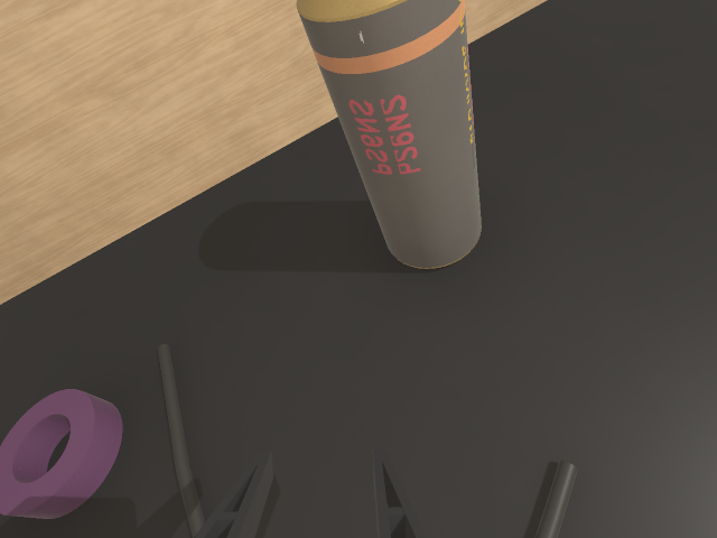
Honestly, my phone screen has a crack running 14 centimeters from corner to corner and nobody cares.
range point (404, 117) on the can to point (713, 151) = 17.9 centimeters
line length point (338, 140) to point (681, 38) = 23.6 centimeters
